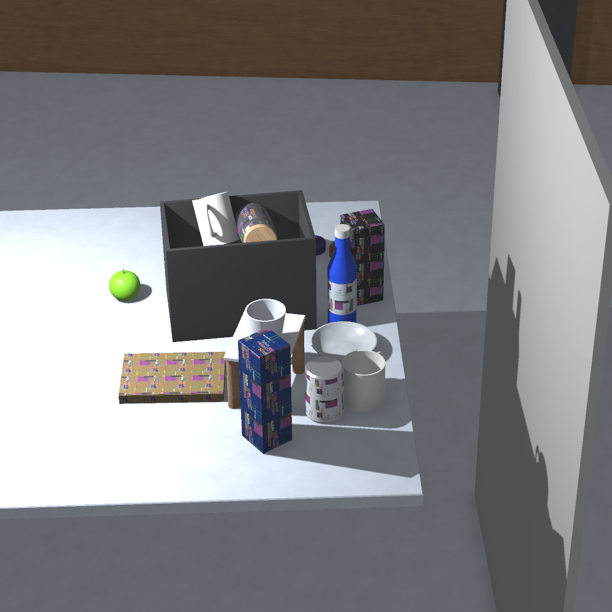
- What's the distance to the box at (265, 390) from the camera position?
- Roughly 2.77 m.
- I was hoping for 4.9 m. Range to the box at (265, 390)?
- Roughly 2.77 m.
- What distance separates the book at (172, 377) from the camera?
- Roughly 3.01 m.
